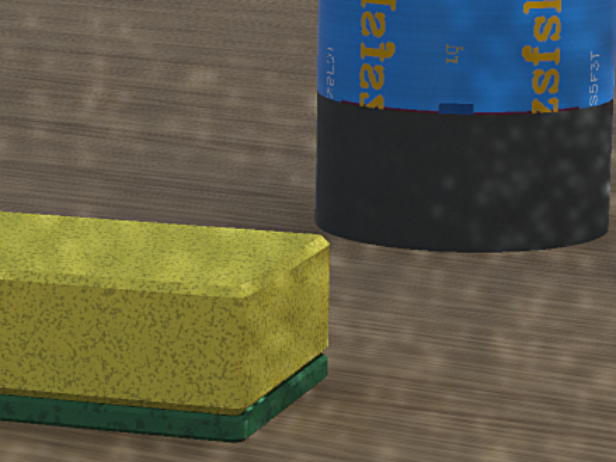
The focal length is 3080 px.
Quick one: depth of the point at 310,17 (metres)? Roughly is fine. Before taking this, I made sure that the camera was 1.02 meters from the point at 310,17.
1.02 meters
